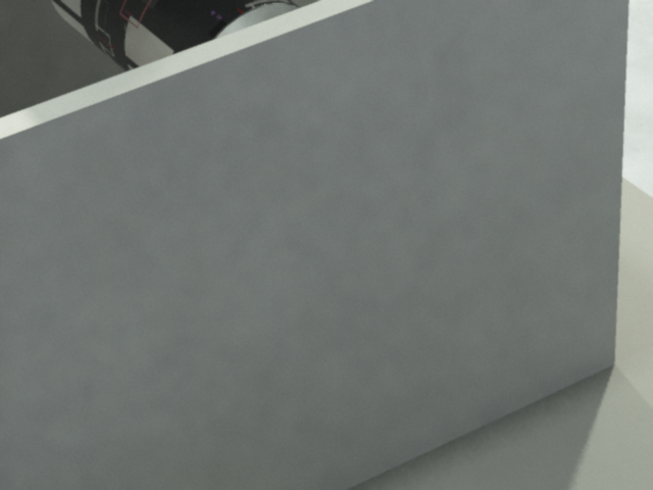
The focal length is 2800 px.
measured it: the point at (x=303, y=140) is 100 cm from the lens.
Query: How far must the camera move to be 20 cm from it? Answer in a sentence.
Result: It works out to 80 cm.
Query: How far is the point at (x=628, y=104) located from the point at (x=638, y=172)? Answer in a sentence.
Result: I get 12.7 cm.
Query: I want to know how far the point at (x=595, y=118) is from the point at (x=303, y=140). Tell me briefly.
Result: Straight line: 14.2 cm.
